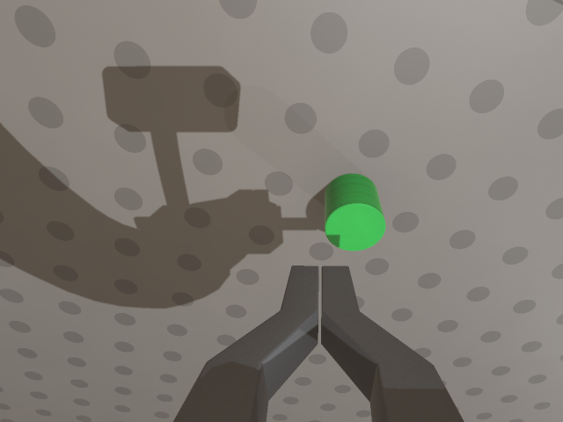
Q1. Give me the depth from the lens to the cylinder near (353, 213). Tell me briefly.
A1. 203 mm.

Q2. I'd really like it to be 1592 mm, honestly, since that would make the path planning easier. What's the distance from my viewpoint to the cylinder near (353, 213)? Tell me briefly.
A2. Close to 203 mm.

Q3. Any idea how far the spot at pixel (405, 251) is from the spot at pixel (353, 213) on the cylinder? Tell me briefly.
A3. Approximately 92 mm.

